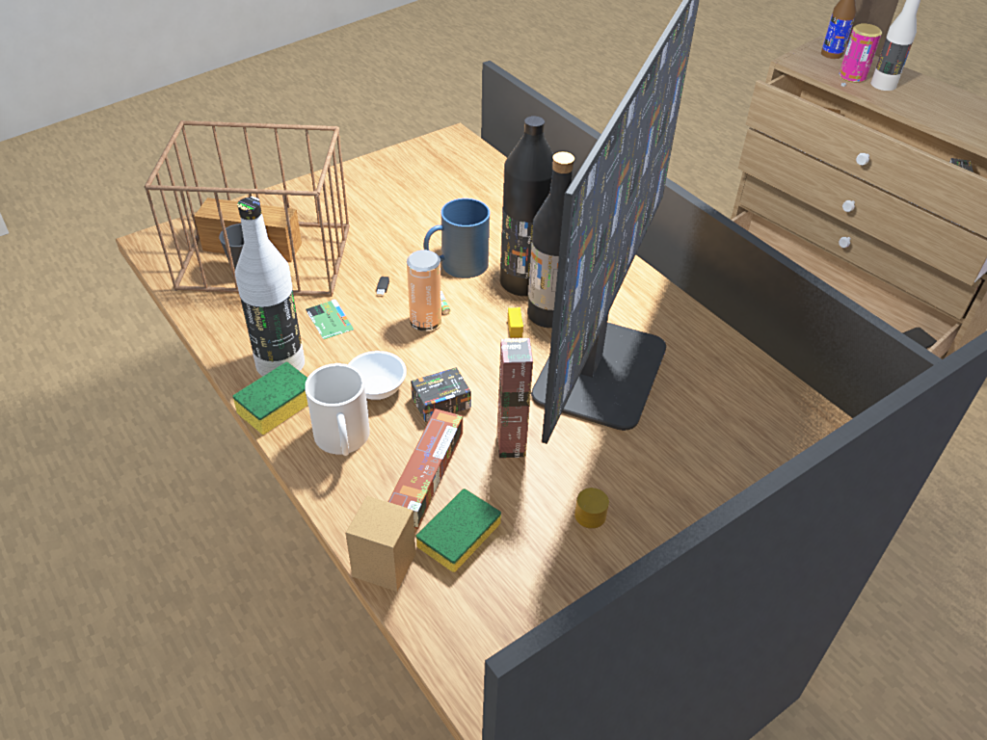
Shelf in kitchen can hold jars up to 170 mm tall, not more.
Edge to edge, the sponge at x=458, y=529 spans 70 mm.
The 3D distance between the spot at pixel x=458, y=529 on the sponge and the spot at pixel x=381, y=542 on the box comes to 135 mm.
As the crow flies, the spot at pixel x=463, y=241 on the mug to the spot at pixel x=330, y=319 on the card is 261 mm.
